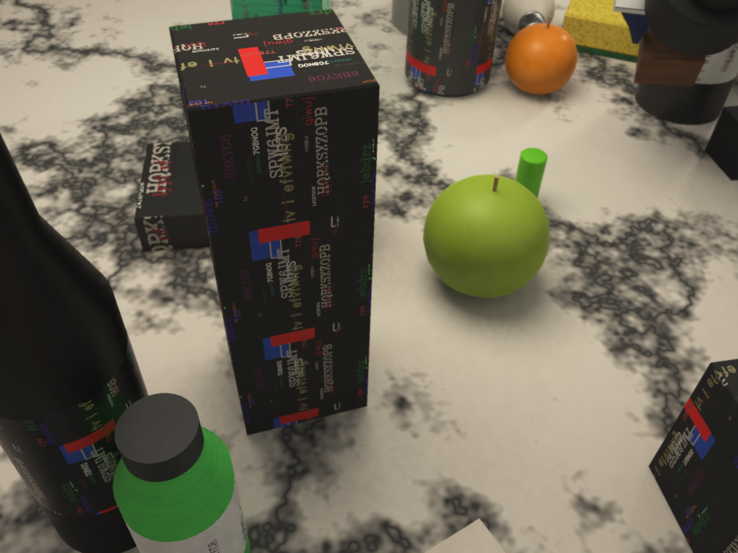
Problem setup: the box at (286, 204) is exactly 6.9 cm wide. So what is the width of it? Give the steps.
True size ≈ 6.9 cm (given)
So the width is 6.9 cm.
